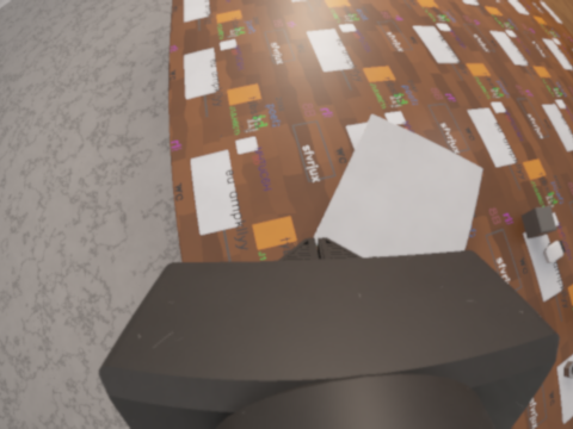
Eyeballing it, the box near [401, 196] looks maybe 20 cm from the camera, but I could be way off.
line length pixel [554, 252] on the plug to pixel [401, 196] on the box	21 cm.
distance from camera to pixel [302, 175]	29 cm.
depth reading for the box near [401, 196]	24 cm.
